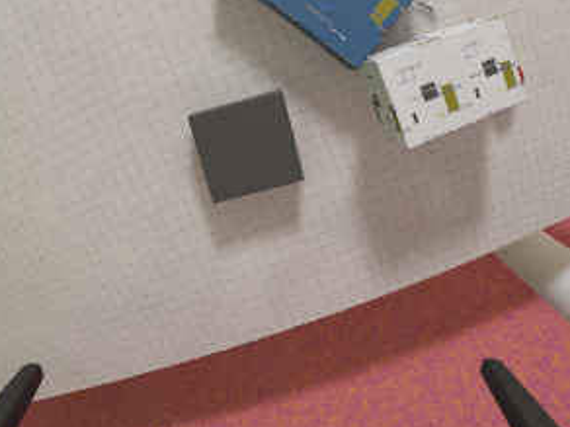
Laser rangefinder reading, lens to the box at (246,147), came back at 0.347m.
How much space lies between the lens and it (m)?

0.347

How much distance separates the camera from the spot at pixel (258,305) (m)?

0.421

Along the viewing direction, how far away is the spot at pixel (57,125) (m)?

0.355

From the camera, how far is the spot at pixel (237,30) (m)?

0.342

